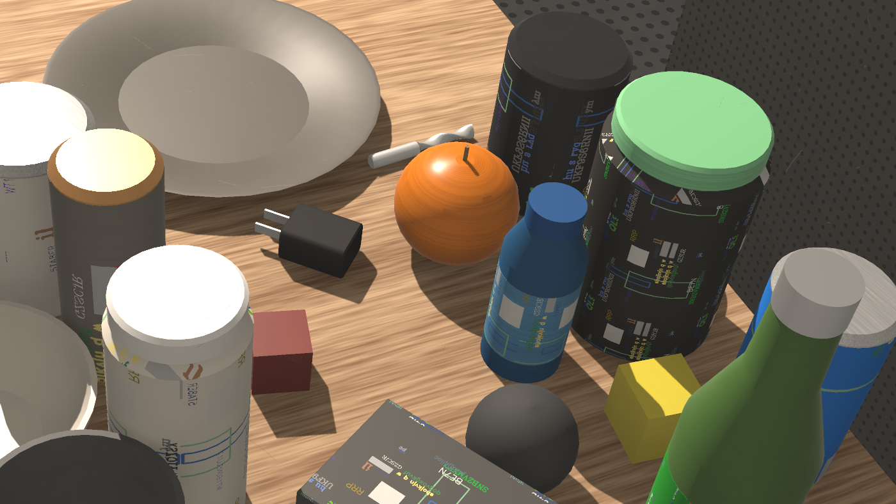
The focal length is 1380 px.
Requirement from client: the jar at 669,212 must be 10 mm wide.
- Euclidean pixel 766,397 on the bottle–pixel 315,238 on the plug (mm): 327
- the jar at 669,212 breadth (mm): 87
